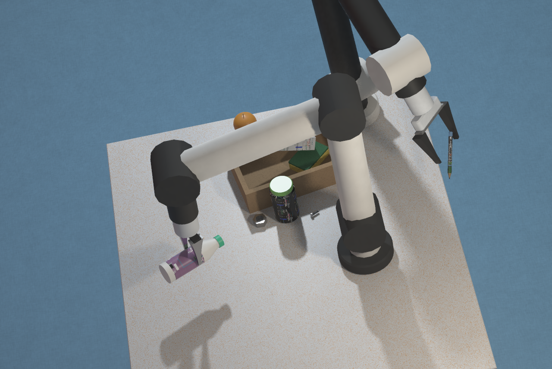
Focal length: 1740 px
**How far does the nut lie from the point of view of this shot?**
around 4.51m

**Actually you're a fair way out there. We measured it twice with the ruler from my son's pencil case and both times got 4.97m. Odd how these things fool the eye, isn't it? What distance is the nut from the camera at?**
4.97m

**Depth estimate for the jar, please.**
around 4.87m

